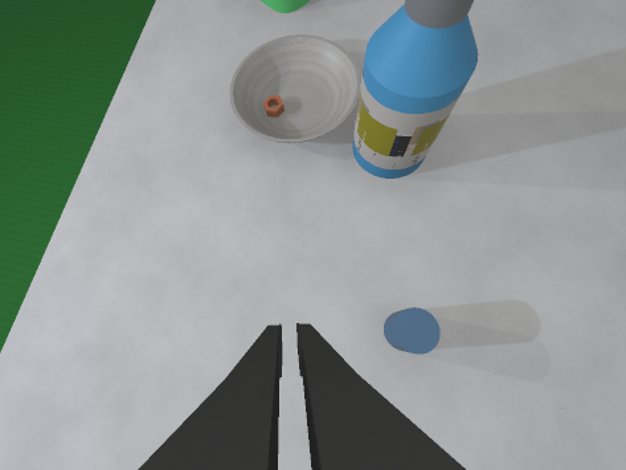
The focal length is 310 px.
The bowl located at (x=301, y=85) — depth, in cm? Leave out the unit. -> 29
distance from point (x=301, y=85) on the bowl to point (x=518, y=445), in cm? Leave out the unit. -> 31
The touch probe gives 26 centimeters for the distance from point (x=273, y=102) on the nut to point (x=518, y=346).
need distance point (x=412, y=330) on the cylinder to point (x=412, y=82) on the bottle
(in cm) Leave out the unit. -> 14
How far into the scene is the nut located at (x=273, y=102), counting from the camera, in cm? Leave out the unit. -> 27
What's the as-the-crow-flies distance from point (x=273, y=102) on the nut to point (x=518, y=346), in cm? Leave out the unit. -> 26
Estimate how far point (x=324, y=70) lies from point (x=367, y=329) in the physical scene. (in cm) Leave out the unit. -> 22
